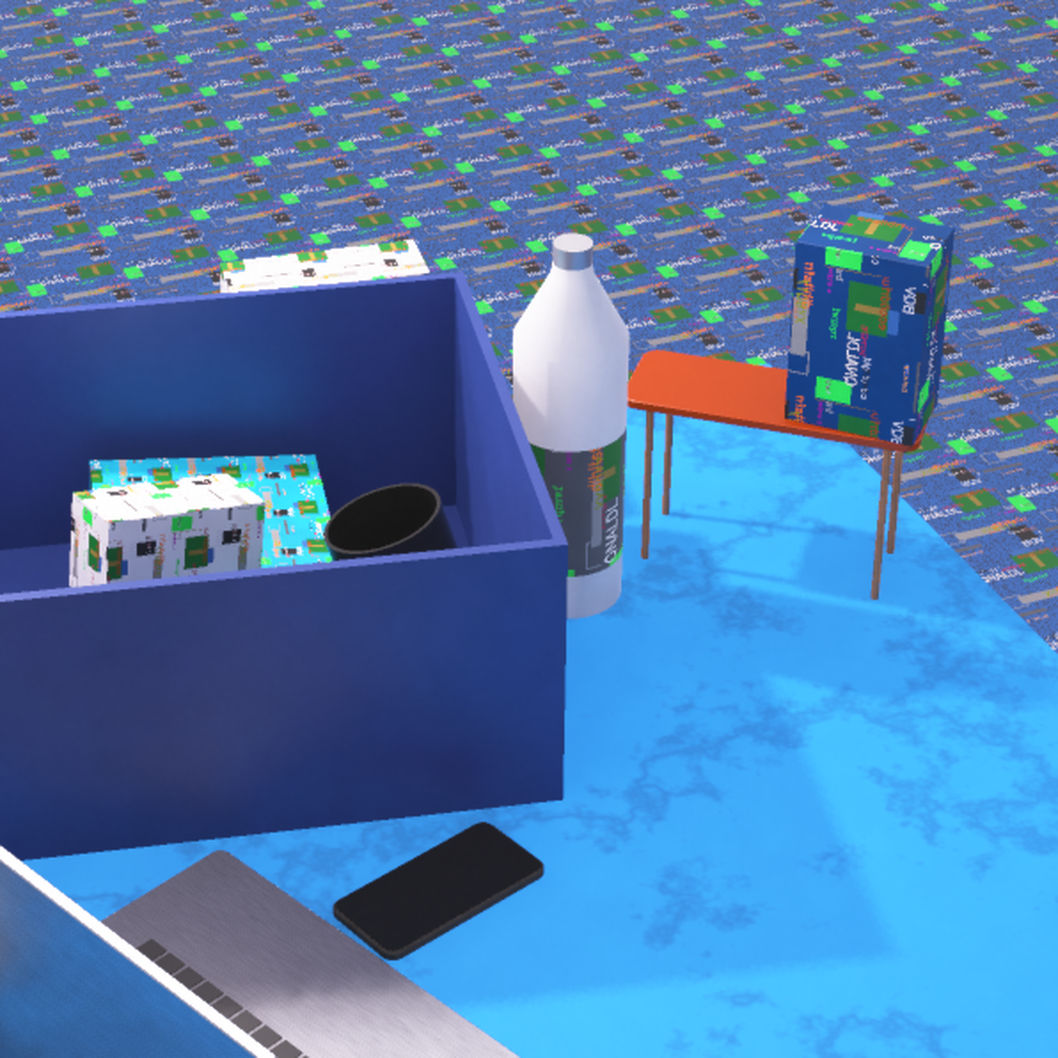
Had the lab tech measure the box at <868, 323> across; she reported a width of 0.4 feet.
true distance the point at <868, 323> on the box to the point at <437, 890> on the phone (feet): 1.9
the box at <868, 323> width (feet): 0.4
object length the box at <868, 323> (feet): 0.6
